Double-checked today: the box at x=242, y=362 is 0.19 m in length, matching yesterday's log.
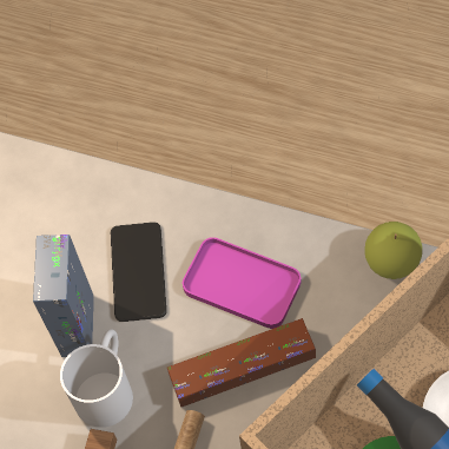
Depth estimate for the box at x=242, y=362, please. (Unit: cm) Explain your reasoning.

True span = 19.0 cm (given)
Opposite edges: (173, 387), (309, 337)
Span in the image = sqrt((309 - 173)^2 + (387 - 337)^2) = 145 px
Focal length ≈ 1190 px
Distance from the camera = focal length * true span / span in the image = 1190 * 19.0 / 145 = 155.9 cm
